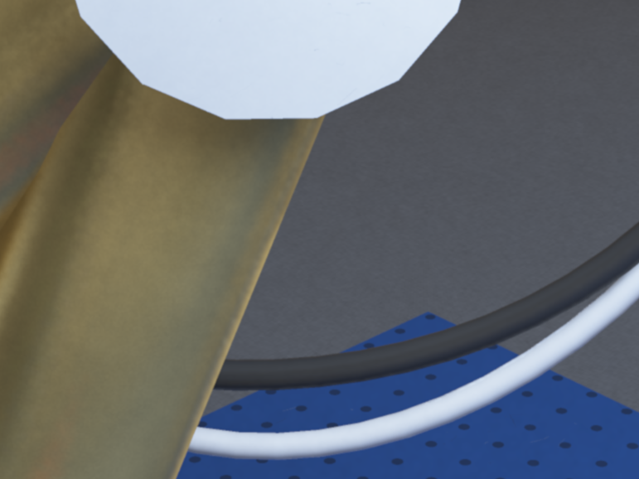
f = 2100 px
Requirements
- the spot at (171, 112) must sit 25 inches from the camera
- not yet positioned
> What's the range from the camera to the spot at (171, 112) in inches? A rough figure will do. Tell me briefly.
Depth: 23 inches.
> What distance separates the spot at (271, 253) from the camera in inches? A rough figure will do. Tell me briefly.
Maybe 117 inches.
